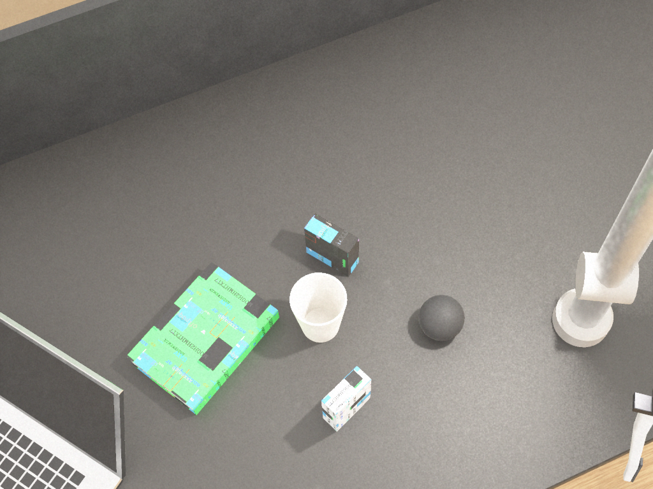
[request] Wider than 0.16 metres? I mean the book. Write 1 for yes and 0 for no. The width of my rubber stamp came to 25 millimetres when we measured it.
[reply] 0
